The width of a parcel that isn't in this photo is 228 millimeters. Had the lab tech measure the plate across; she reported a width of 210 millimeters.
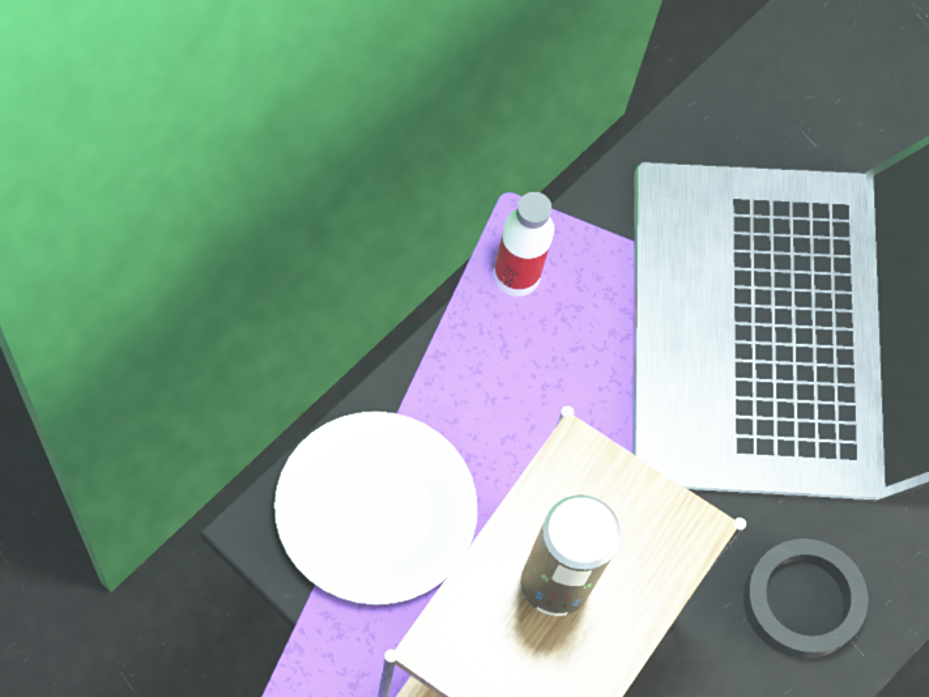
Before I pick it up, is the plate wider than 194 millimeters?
yes

